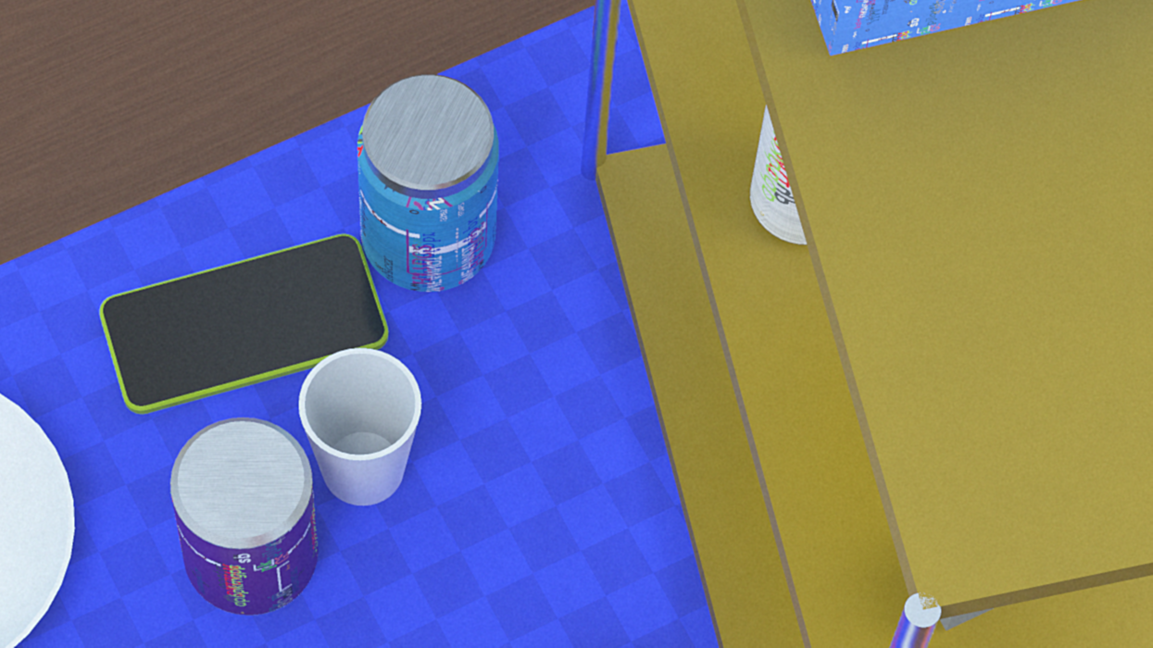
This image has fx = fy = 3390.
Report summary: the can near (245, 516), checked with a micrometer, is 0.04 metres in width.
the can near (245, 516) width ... 0.04 metres
